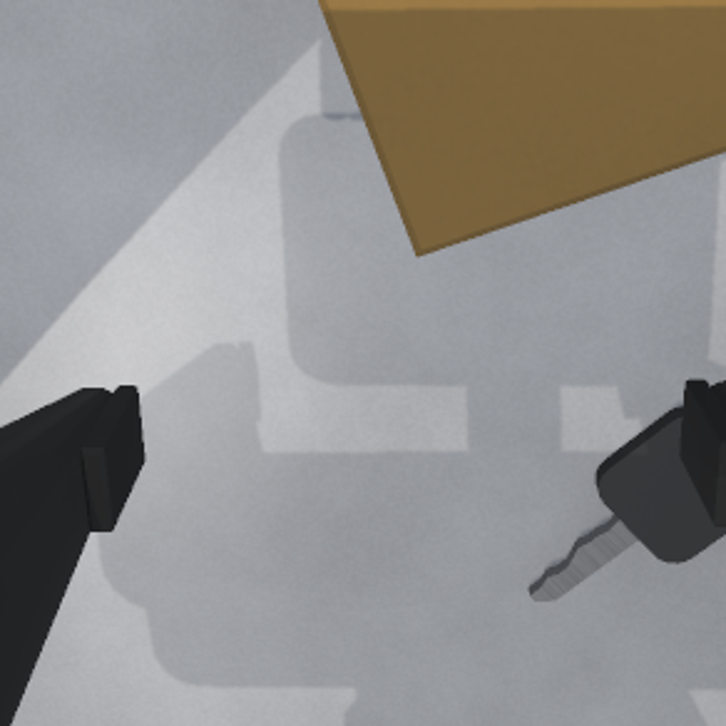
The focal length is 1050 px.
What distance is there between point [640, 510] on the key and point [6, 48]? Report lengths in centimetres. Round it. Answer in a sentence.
The segment joining point [640, 510] on the key and point [6, 48] has a length of 13 cm.
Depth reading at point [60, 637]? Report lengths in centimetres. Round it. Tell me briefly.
The camera is separated from point [60, 637] by 21 cm.
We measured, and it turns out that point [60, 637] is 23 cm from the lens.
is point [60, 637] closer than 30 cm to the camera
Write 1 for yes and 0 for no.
1
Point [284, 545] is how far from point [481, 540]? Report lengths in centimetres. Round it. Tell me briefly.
Going straight from point [481, 540] to point [284, 545] covers 4 cm.
